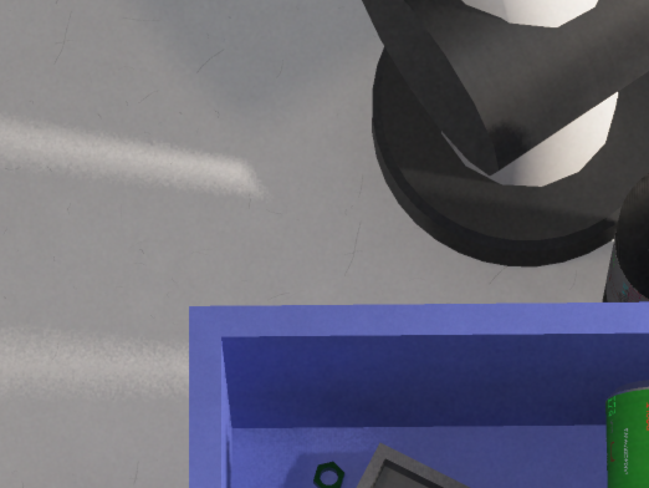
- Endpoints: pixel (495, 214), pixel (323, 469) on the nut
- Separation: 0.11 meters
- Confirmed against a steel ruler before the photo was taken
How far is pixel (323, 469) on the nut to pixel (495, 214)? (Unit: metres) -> 0.11 meters.
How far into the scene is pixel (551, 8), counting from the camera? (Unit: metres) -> 1.45 meters.
